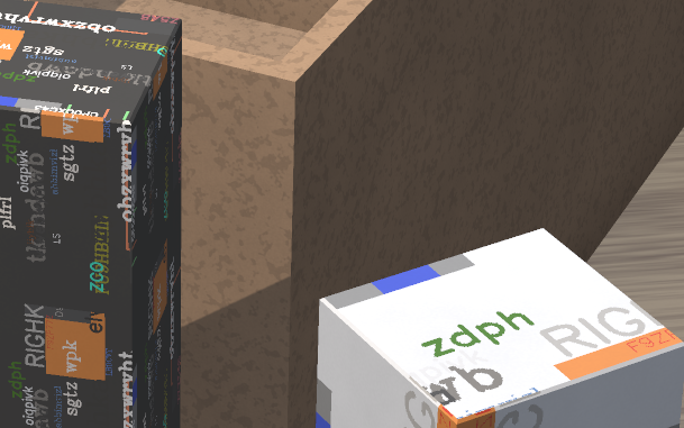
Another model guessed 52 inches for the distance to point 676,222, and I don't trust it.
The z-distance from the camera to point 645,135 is 53 inches.
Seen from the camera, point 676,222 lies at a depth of 53 inches.
